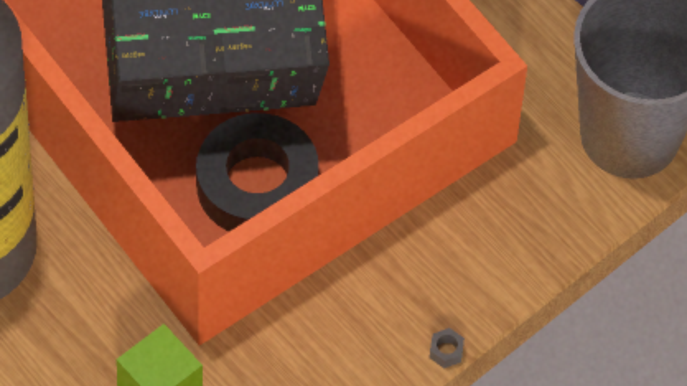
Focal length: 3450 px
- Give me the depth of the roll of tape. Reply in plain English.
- That's 1.76 metres.
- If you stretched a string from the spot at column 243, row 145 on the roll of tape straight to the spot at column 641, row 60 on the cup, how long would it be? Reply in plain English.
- Roughly 0.21 metres in a straight line.
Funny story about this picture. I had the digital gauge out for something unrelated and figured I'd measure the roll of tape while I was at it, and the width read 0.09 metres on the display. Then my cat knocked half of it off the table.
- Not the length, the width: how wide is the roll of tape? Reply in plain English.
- Using the given value, 0.09 metres.
